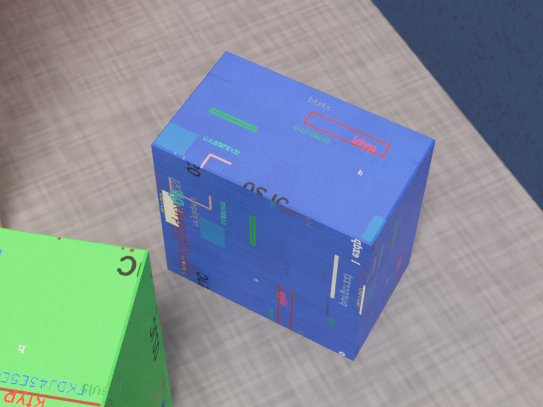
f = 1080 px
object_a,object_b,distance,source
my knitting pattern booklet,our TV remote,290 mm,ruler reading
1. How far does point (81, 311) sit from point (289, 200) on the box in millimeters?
Close to 96 mm.
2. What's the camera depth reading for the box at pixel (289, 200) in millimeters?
Approximately 386 mm.
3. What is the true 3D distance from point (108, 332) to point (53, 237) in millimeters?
About 39 mm, straight-line.
